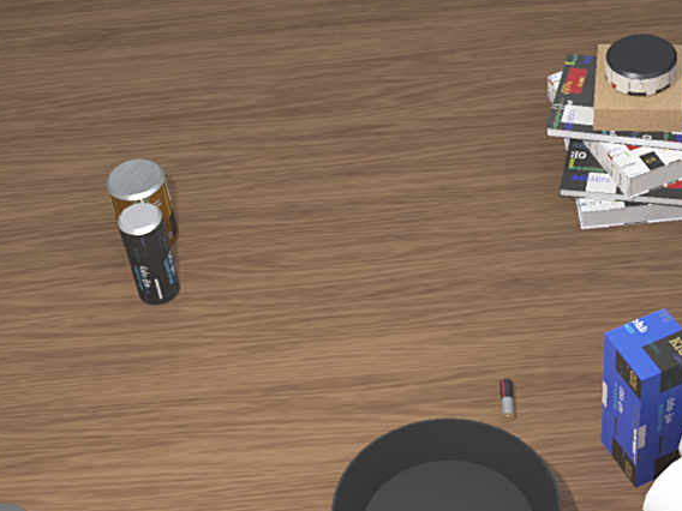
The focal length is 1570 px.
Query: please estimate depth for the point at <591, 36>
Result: 2.23 m
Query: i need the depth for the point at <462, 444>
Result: 1.73 m
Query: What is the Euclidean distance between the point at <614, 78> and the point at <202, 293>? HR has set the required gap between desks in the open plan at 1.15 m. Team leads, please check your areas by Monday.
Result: 0.57 m
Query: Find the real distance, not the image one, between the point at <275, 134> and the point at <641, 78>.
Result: 0.51 m
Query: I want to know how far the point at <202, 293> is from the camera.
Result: 1.96 m
